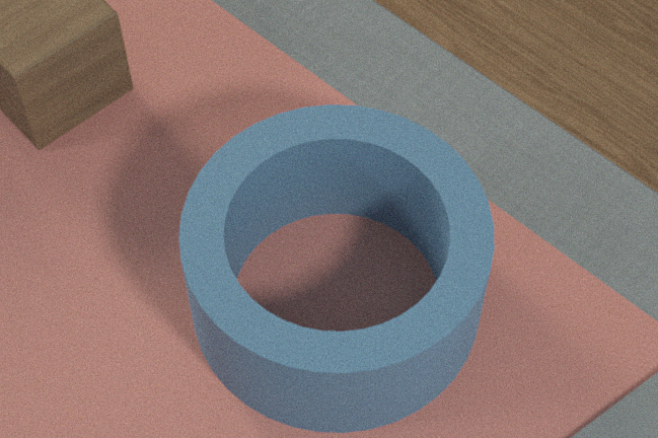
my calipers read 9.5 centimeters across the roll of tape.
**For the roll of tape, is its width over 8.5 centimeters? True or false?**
True.

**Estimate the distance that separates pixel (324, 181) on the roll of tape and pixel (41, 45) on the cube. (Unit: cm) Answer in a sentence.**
Pixel (324, 181) on the roll of tape and pixel (41, 45) on the cube are 10.5 centimeters apart.

